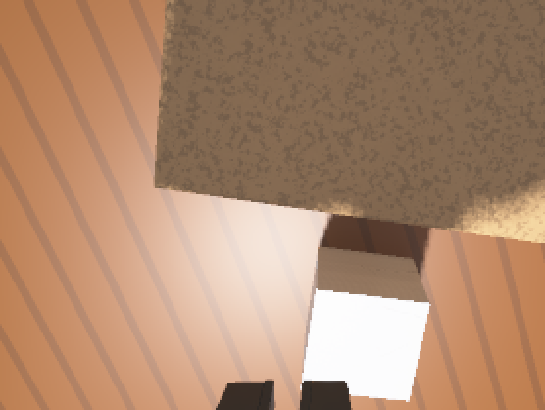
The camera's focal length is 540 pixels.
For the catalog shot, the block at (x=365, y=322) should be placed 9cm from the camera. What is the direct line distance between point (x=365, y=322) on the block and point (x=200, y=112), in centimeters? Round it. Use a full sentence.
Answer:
The vector from point (x=365, y=322) on the block to point (x=200, y=112) has a length of 9cm.
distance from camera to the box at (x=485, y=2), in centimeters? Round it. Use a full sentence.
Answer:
The depth of the box at (x=485, y=2) is 9cm.
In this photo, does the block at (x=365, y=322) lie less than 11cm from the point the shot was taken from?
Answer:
Nope.
